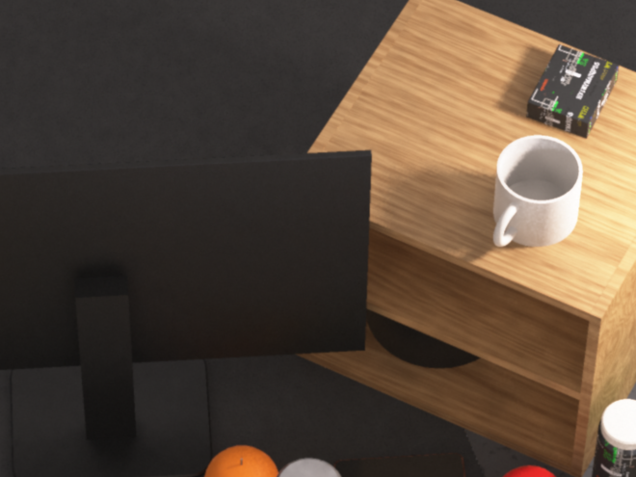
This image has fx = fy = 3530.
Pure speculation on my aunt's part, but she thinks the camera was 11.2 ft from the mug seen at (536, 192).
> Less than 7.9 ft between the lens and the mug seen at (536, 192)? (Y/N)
N
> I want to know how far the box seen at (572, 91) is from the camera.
about 12.4 ft
